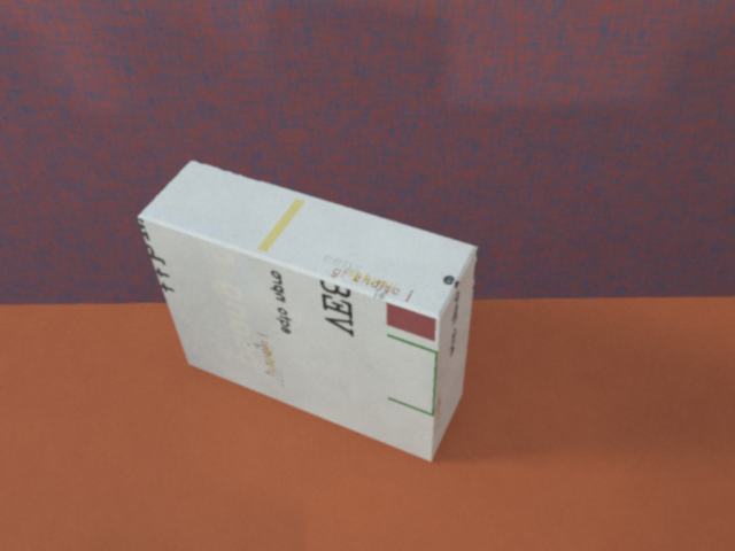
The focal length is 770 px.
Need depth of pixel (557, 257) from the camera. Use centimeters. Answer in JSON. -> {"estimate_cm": 62.2}
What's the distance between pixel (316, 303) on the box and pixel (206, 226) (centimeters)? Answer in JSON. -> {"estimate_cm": 3.5}
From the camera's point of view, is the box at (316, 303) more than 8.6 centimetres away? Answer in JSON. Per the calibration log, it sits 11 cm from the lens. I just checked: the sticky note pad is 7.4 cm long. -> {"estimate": true}
